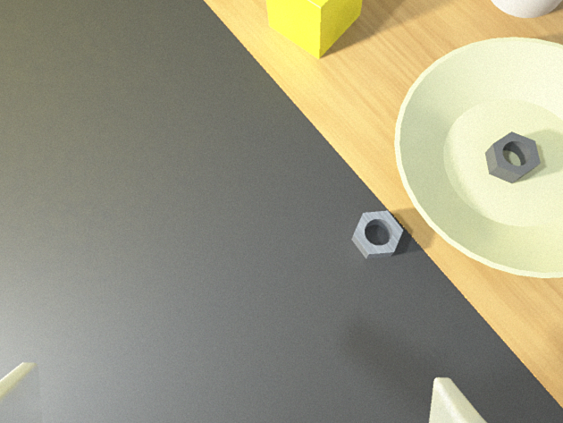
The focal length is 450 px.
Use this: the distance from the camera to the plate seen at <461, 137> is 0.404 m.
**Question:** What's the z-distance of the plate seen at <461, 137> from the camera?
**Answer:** 0.404 m.

